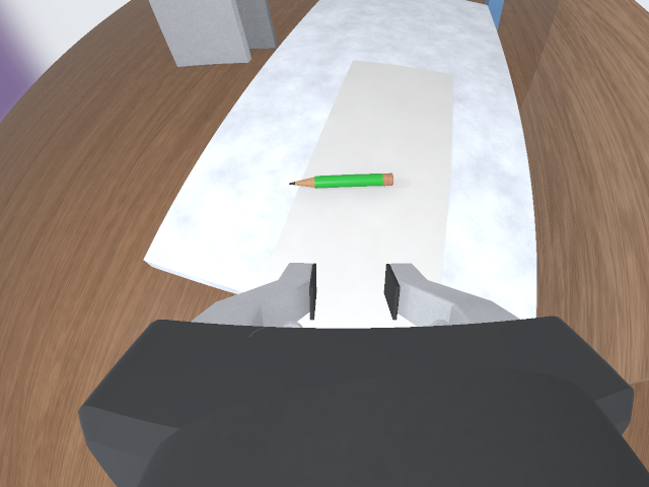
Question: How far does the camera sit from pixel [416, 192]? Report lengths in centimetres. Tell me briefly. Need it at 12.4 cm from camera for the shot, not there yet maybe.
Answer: It's about 40.9 centimetres away.

